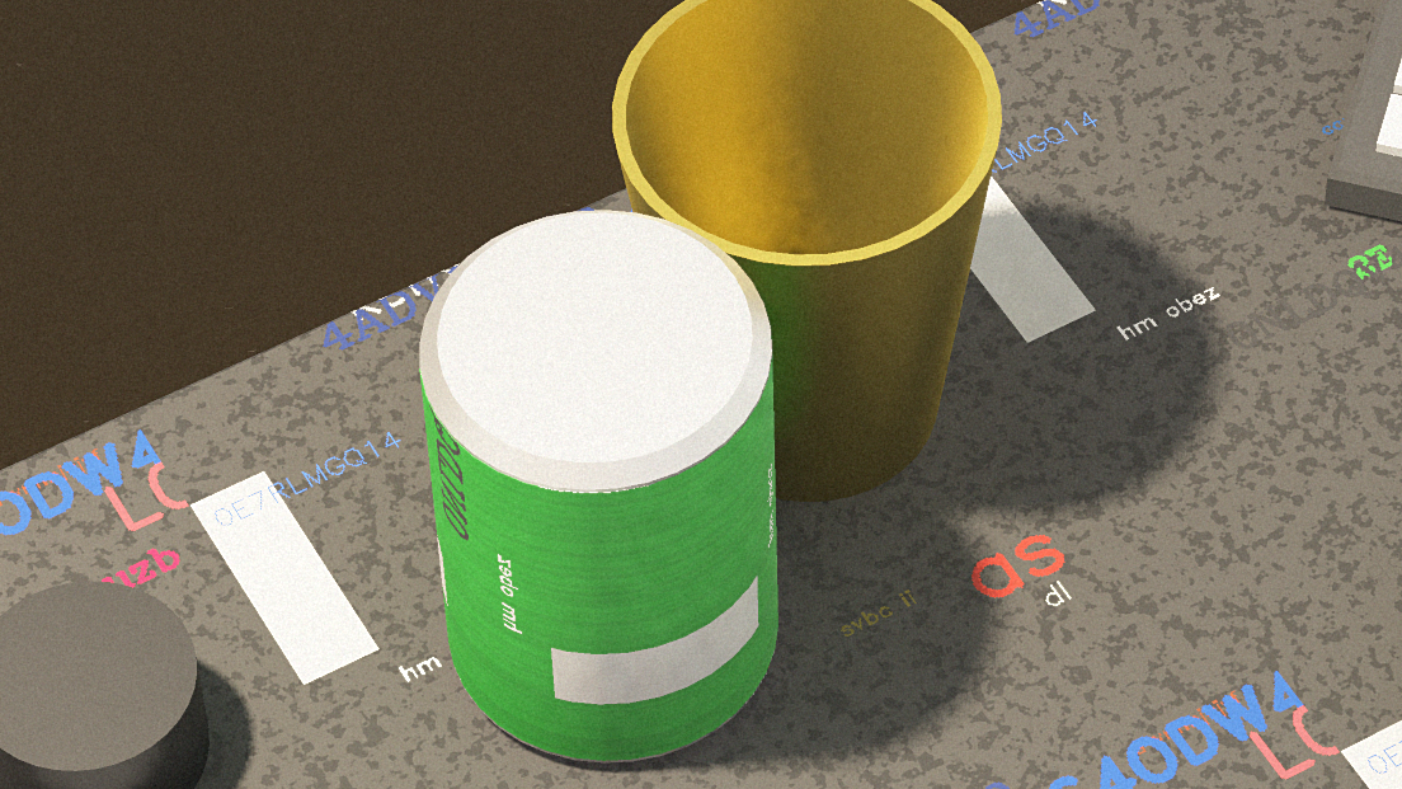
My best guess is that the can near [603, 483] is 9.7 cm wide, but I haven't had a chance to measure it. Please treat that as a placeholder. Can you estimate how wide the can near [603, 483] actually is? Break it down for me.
Distance from the camera ≈ 116.4 cm
Endpoints: (434, 493), (774, 479)
Size in the image = √((774 - 434)² + (493 - 479)²) = 340 px
Focal length ≈ 5480 px
True size = distance from the camera × size in the image / focal length = 116.4 × 340 / 5480 = 7.2 cm
